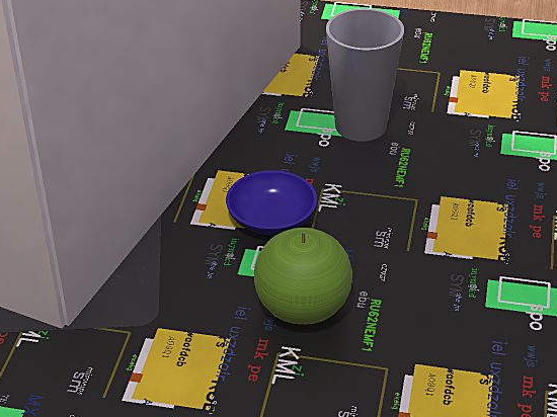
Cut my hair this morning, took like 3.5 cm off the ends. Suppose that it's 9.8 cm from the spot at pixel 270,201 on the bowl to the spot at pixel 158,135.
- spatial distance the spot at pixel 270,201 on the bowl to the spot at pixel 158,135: 9.8 cm
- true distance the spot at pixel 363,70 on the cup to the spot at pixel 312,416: 27.4 cm
